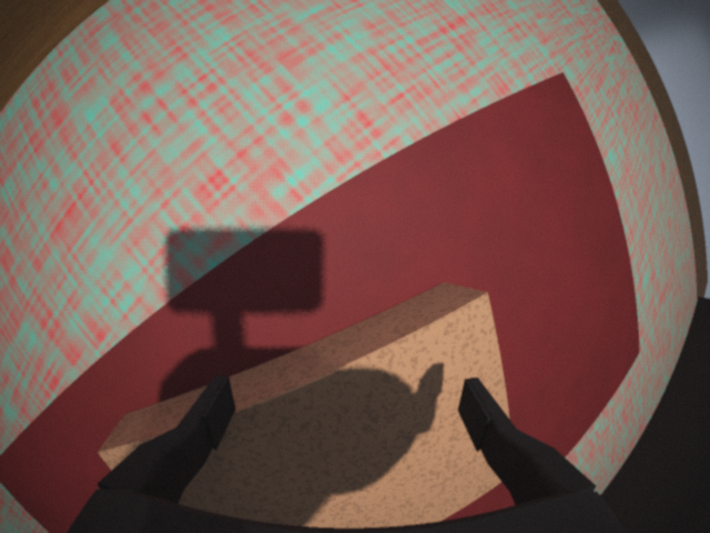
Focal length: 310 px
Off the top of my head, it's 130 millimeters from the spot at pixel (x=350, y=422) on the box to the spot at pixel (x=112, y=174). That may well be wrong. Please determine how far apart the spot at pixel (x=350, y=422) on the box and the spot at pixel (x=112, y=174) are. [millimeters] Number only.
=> 156
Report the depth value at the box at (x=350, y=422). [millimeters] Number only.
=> 110
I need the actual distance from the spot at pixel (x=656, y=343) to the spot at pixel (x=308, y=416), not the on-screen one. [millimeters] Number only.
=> 474
